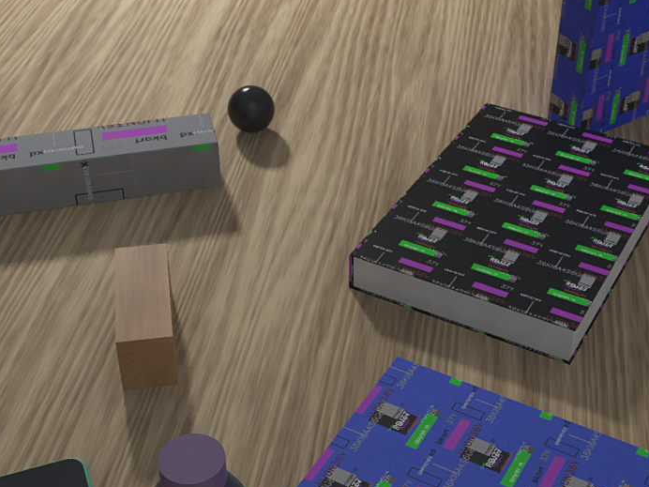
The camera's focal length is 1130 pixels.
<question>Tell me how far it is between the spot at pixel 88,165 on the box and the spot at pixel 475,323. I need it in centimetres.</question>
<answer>30.7cm</answer>
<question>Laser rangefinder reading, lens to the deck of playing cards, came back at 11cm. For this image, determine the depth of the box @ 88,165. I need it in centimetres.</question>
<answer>82.7cm</answer>
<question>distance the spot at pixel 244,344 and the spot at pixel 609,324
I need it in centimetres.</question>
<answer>23.8cm</answer>
